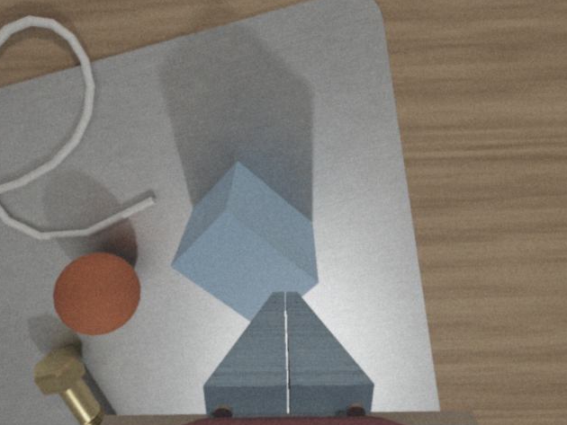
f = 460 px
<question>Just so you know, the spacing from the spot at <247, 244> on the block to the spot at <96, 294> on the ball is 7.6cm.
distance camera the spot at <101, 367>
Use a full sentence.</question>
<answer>The camera sees the spot at <101, 367> at a depth of 26.4cm.</answer>
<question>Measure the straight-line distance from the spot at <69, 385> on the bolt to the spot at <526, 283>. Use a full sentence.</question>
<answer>Measured in 3D, the distance from the spot at <69, 385> on the bolt to the spot at <526, 283> is 24.3cm.</answer>
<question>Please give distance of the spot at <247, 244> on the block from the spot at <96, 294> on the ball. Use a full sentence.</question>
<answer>The direct distance between the spot at <247, 244> on the block and the spot at <96, 294> on the ball works out to 7.6cm.</answer>
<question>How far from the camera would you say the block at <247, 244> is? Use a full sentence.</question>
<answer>Seen from the camera, the block at <247, 244> lies at a depth of 16.9cm.</answer>
